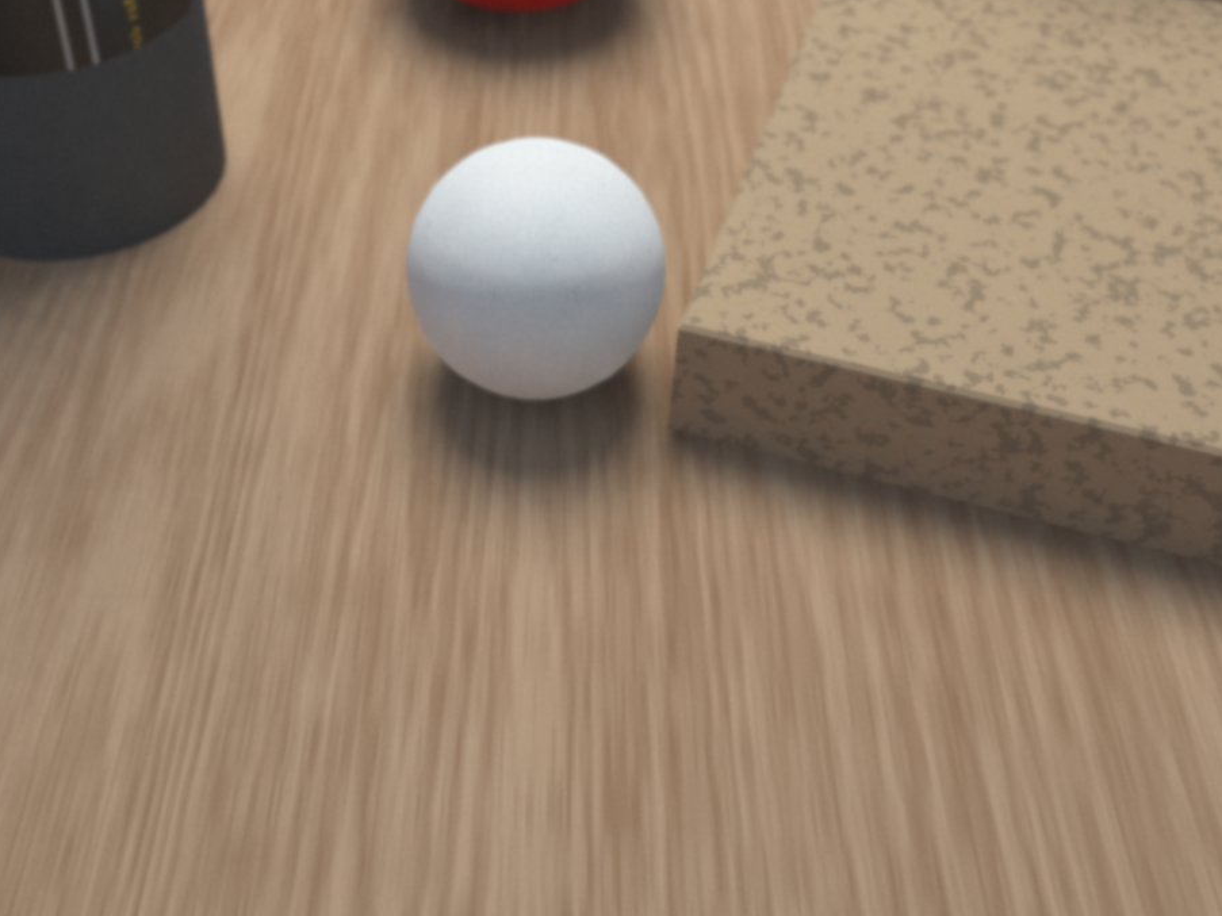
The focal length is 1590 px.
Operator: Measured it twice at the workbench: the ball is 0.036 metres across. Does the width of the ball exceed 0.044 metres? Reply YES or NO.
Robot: NO
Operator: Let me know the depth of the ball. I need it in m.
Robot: ~0.212 metres
